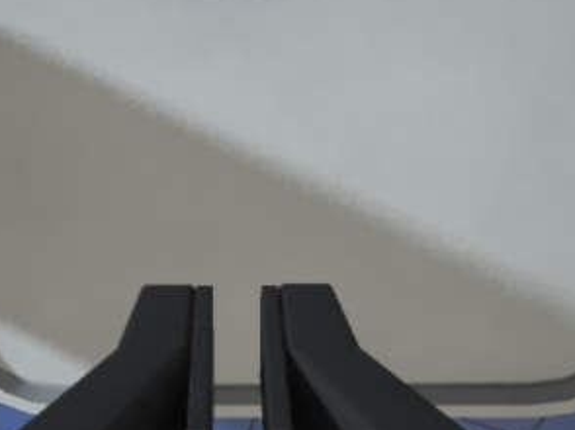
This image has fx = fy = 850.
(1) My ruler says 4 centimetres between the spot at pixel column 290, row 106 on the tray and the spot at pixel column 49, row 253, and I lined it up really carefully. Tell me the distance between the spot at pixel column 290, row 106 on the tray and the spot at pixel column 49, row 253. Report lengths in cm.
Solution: 4 centimetres
